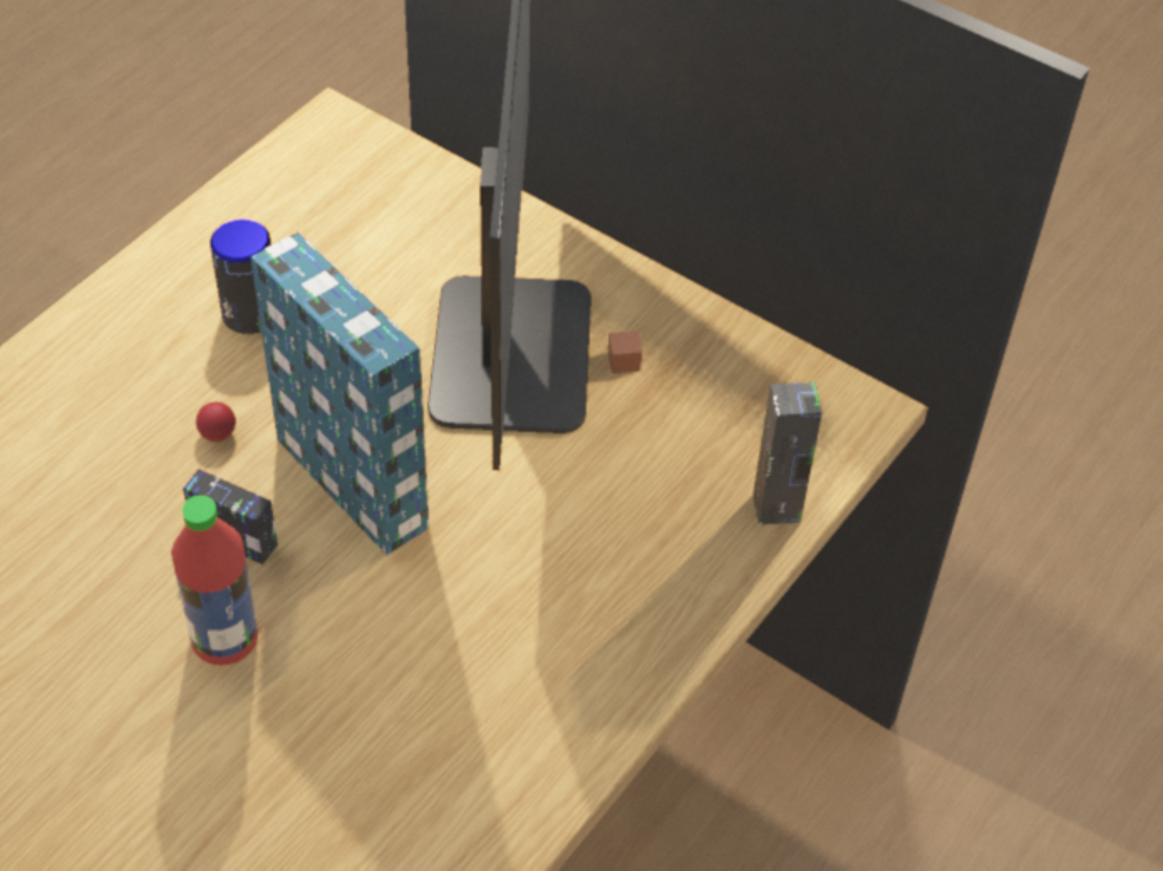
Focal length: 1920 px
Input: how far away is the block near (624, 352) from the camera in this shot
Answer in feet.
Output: 6.8 ft
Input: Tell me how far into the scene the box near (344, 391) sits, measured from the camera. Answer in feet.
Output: 5.9 ft
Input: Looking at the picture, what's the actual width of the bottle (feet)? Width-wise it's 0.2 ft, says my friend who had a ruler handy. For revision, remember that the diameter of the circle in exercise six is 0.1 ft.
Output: 0.2 ft
